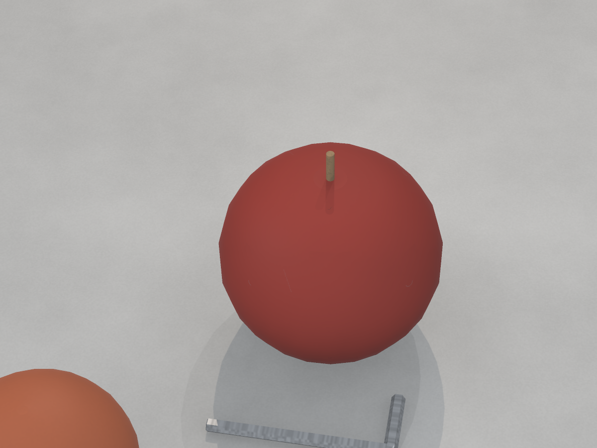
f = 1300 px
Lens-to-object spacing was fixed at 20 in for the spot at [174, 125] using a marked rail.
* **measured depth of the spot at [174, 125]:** 20 in
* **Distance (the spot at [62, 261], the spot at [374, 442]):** 5.3 in
